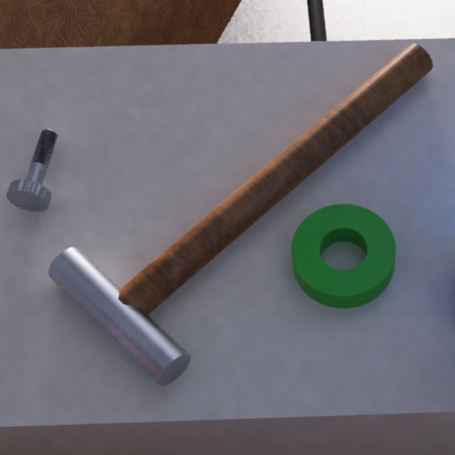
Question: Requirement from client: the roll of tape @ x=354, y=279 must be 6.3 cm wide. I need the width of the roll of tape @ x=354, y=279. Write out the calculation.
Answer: Distance ≈ 69.6 cm
Opposite edges: (291, 256), (395, 256)
Size in pixels = 395 - 291 = 104 px
Focal length ≈ 1050 px
Real size = distance * size in pixels / focal length = 69.6 * 104 / 1050 = 6.9 cm
